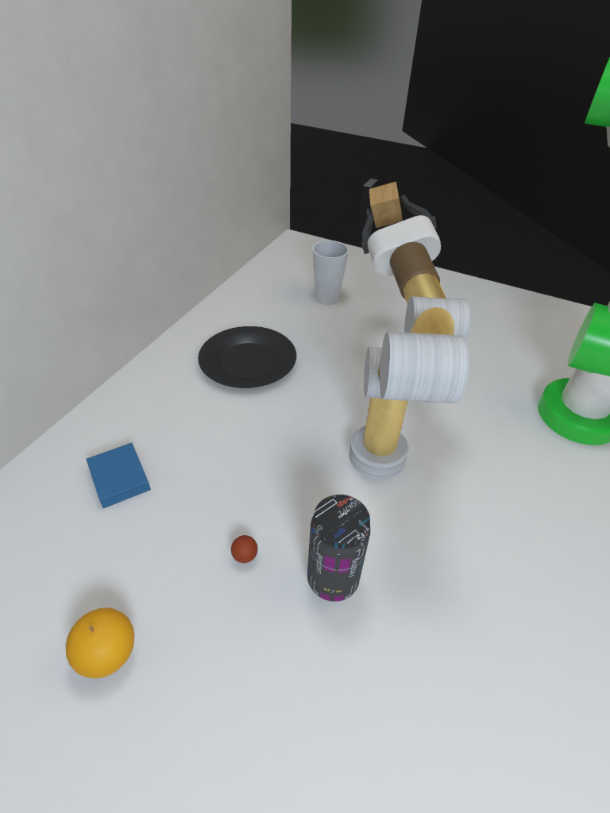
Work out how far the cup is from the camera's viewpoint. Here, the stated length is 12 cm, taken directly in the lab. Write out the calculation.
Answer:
Physical size ≈ 12.0 cm (given)
Endpoints: (330, 240), (330, 304)
Size in pixels = 304 − 240 = 64 px
Focal length ≈ 500 px
Distance from the camera = focal length × physical size / size in pixels = 500 × 12.0 / 64 = 93.8 cm
